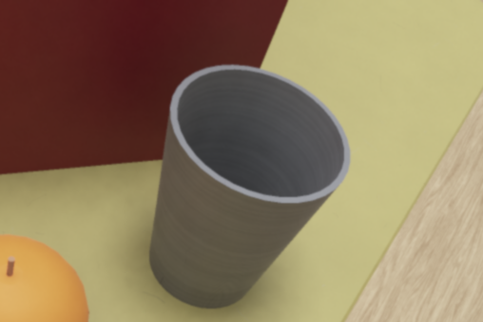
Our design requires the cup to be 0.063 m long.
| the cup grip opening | 0.077 m |
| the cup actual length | 0.118 m |
